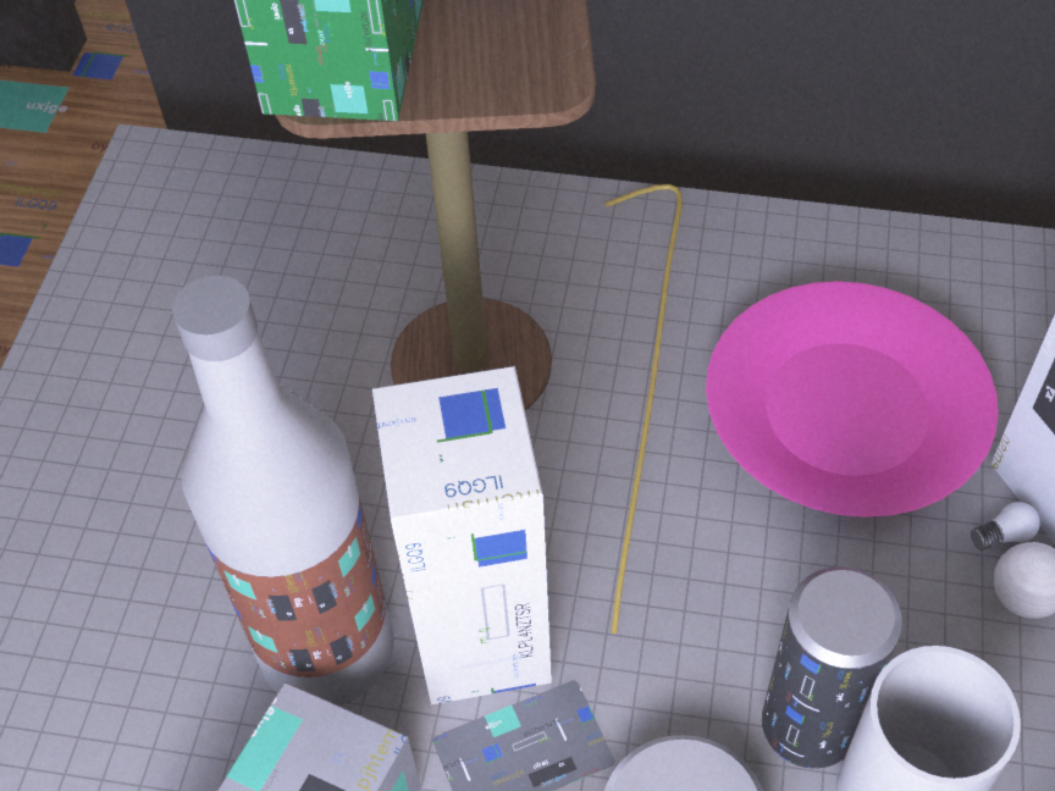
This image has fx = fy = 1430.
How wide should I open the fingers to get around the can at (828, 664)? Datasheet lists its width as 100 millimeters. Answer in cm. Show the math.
True size ~ 10.0 cm (given)
There's nothing to calculate: the width is 10.0 cm.
